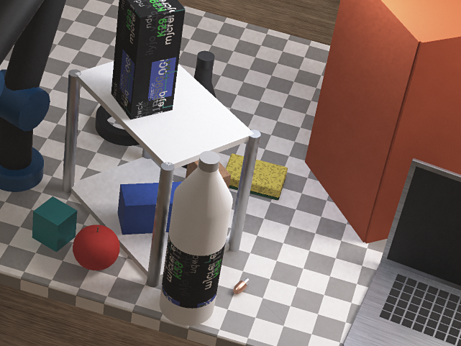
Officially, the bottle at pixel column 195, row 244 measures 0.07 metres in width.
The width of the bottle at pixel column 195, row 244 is 0.07 metres.
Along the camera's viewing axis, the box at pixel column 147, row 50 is 1.48 metres out.
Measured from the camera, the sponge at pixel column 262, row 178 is 1.77 metres away.
